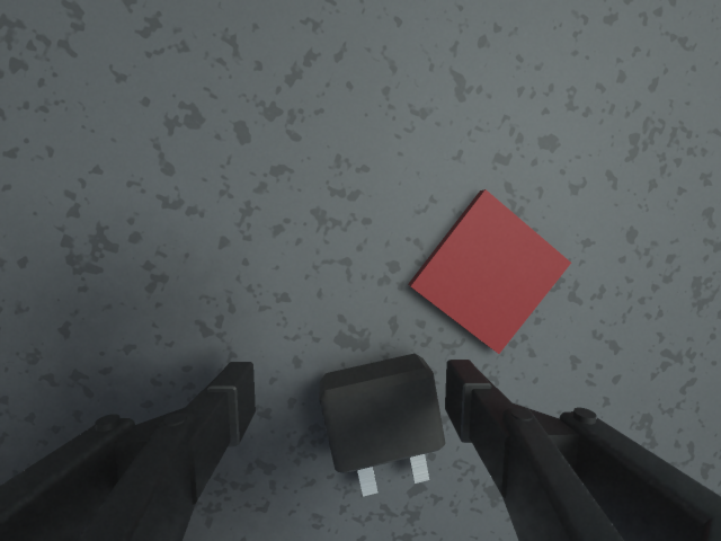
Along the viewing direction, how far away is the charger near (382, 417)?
about 12.8cm
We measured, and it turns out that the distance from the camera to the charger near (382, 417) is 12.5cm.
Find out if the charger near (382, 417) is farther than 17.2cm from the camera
no
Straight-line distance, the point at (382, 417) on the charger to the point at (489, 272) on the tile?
about 7cm
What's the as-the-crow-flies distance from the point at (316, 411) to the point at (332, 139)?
about 11cm
